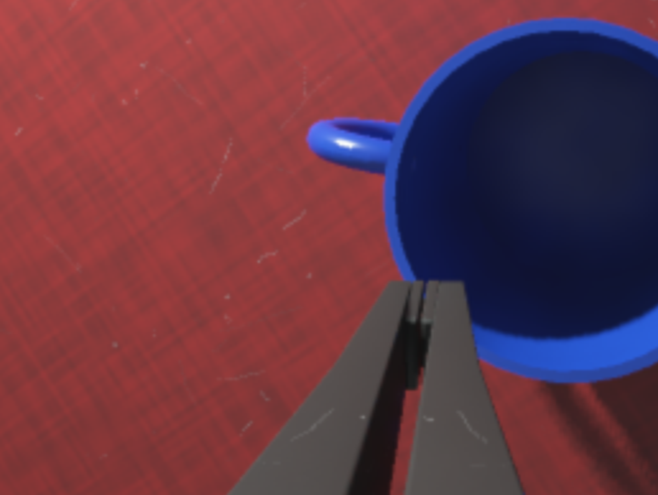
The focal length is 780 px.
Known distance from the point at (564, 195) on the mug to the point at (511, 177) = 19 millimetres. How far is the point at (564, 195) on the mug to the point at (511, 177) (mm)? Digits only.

19

